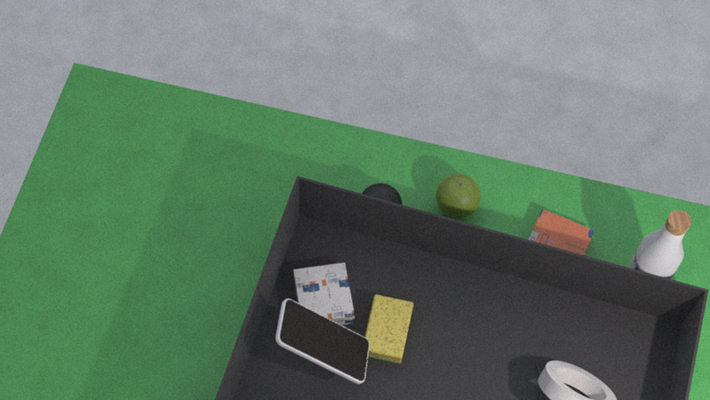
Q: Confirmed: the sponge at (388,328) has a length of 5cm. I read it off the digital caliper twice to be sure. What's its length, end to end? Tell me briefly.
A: 5cm.
